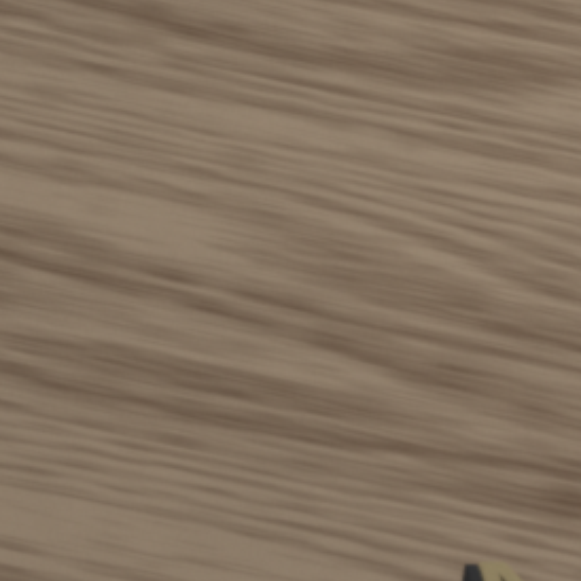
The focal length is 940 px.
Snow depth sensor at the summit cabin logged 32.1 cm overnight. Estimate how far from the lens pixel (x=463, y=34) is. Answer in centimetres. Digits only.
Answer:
32.6
